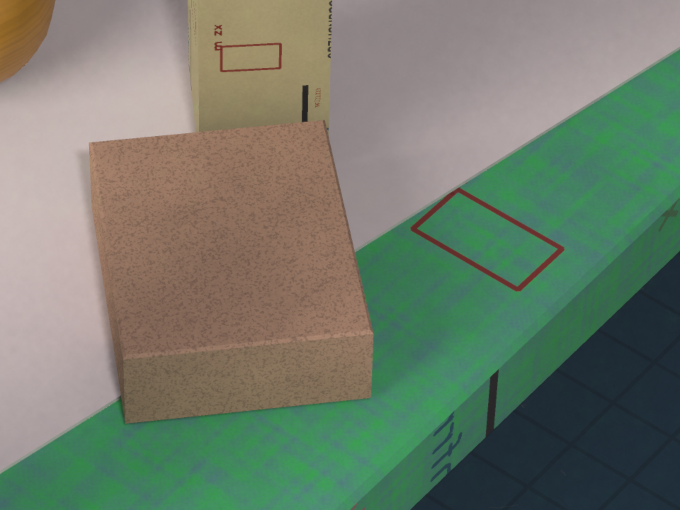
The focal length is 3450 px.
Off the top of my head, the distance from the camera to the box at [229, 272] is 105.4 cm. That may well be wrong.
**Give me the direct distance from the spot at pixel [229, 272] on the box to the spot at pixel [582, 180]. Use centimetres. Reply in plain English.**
It comes to 12.2 cm.

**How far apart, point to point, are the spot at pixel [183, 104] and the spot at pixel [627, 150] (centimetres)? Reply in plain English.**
I'd say 12.9 cm.

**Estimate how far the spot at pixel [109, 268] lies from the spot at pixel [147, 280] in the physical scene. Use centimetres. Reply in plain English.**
I'd say 1.2 cm.

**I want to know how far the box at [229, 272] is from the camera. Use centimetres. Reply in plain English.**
Roughly 91.7 cm from the viewpoint.

